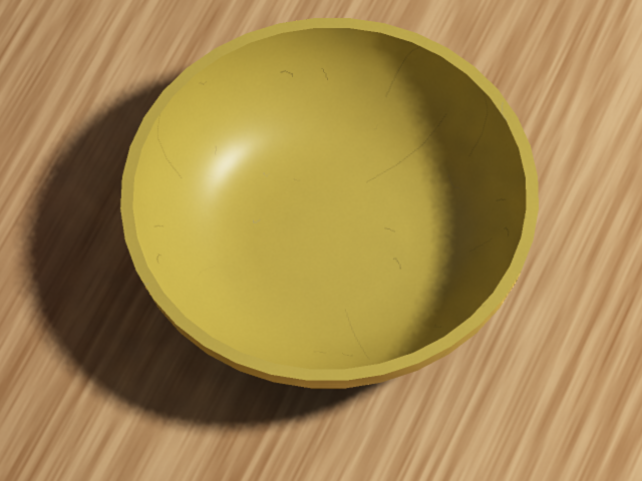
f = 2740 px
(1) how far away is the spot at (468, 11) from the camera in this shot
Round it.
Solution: 29 inches
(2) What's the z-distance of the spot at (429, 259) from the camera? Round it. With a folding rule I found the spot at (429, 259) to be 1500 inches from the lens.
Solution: I think there's been a mix-up: it looks like 27 inches, not 1500 inches.
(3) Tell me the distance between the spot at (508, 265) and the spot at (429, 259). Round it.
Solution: 1 inch
